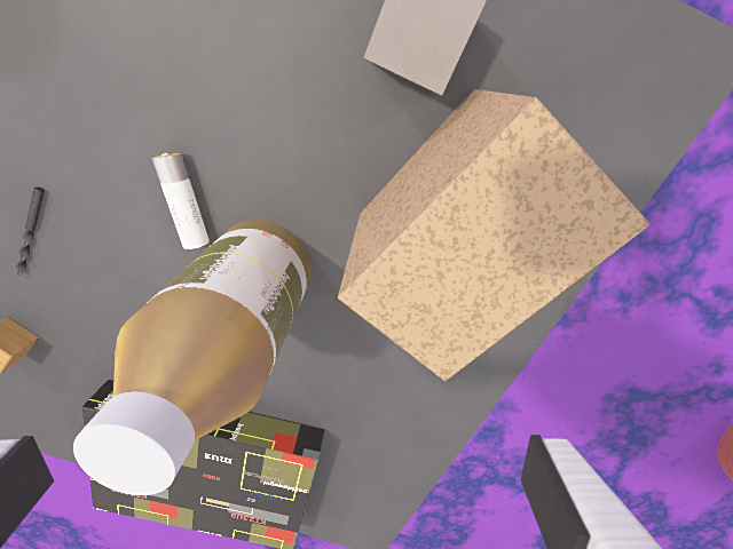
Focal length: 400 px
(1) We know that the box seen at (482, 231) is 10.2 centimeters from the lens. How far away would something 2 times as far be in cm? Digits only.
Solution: 20.4
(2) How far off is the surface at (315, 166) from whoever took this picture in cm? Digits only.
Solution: 17.8
